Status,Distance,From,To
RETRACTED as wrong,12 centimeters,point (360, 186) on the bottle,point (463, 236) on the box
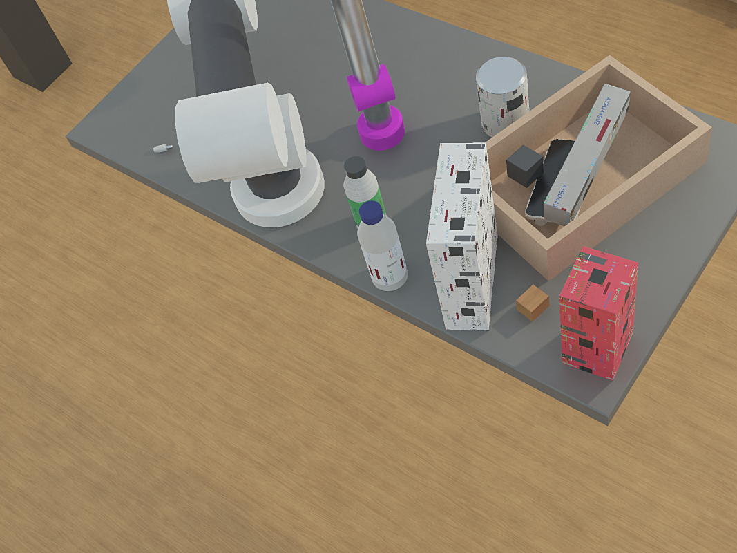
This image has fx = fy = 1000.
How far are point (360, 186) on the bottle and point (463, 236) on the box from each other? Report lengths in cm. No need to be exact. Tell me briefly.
Estimated: 25 centimeters.

